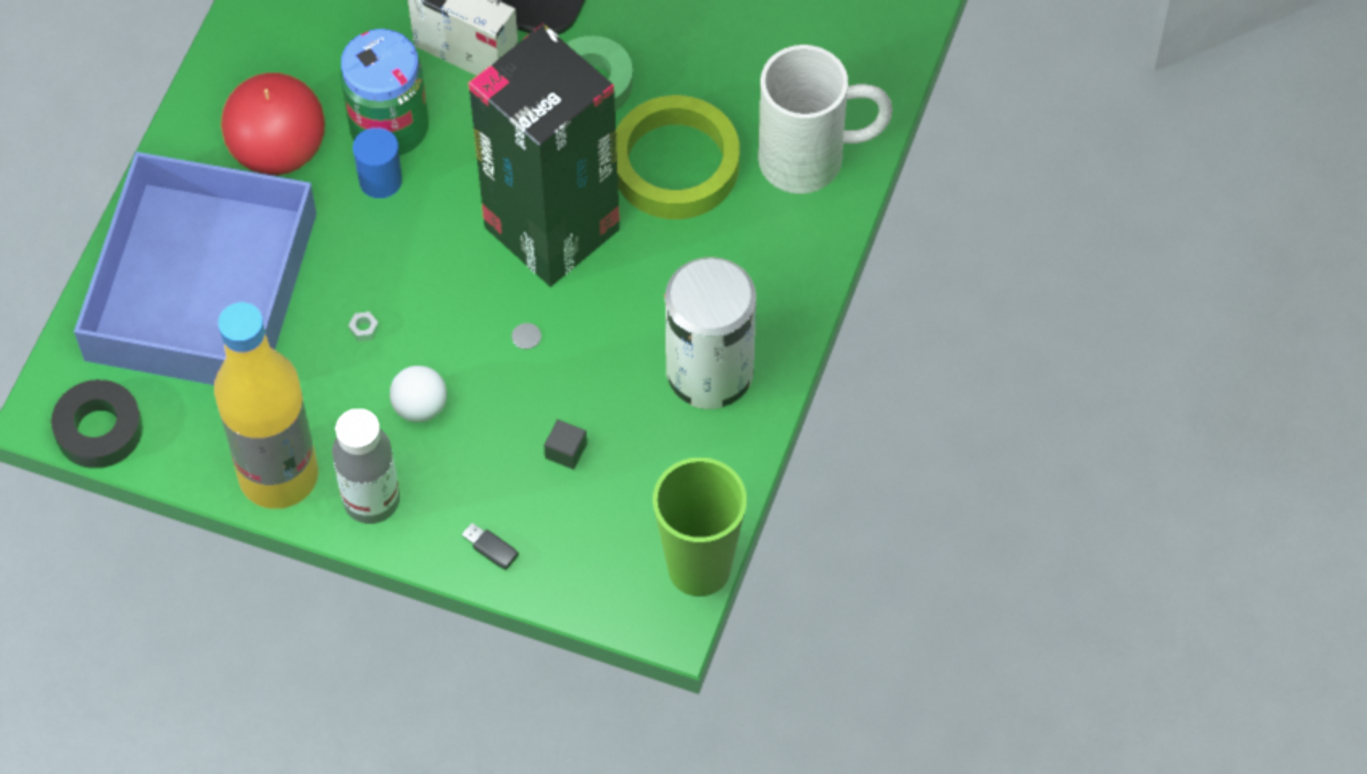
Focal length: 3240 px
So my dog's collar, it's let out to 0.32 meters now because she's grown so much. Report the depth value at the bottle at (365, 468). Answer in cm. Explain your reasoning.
Physical size ≈ 4.0 cm
Opposite edges: (337, 472), (392, 461)
Apparent size = √((392 - 337)² + (472 - 461)²) = 56 px
Depth = focal length × physical size / apparent size = 3240 × 4.0 / 56 = 231.4 cm
